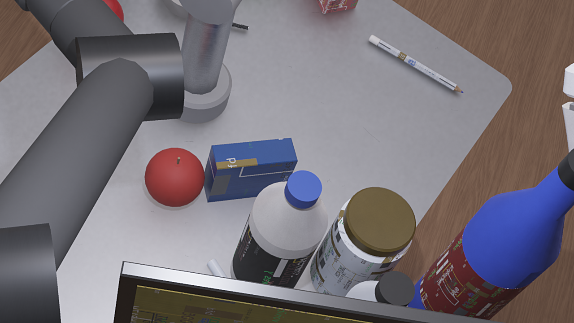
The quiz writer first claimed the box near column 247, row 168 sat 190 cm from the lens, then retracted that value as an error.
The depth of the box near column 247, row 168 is 87.1 cm.
